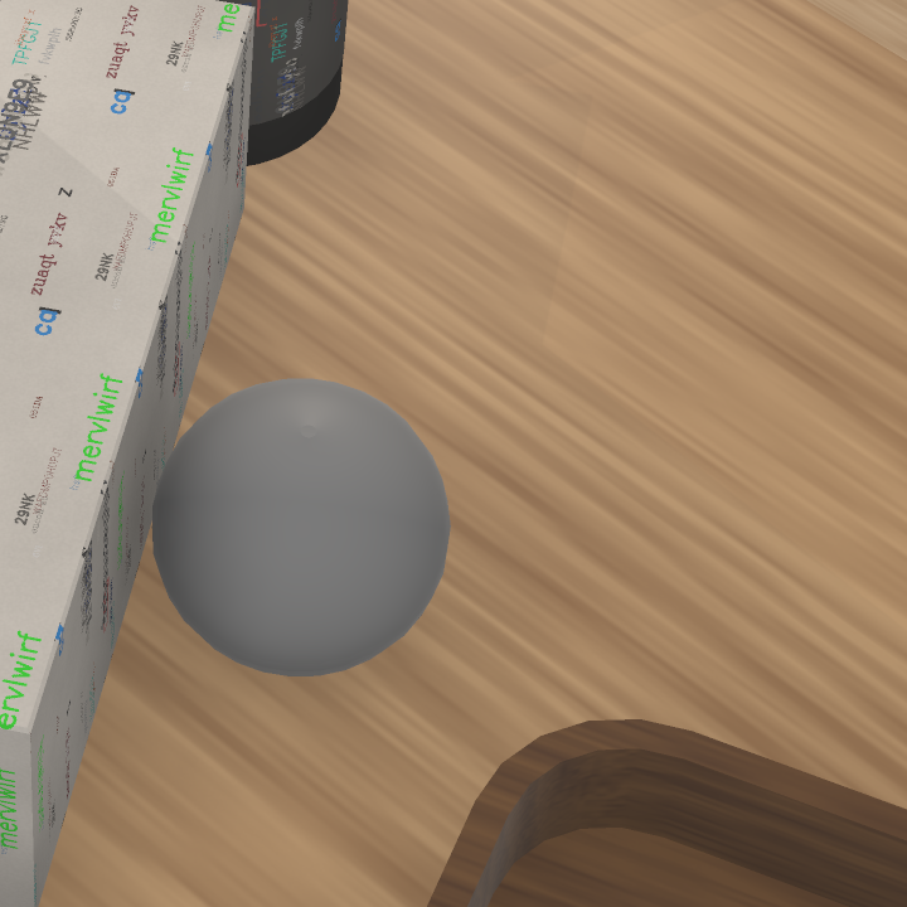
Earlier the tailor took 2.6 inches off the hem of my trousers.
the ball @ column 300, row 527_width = 2.6 inches
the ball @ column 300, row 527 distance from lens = 26.3 inches
